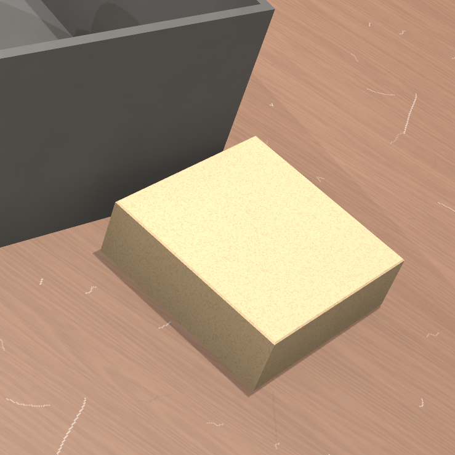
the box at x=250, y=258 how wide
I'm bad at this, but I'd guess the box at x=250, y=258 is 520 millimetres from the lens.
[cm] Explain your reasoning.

Depth ≈ 66.4 cm
Endpoints: (167, 177), (337, 333)
Size in the image = sqrt((337 - 167)^2 + (333 - 177)^2) = 231 px
Focal length ≈ 1320 px
Real size = depth * size in the image / focal length = 66.4 * 231 / 1320 = 11.6 cm
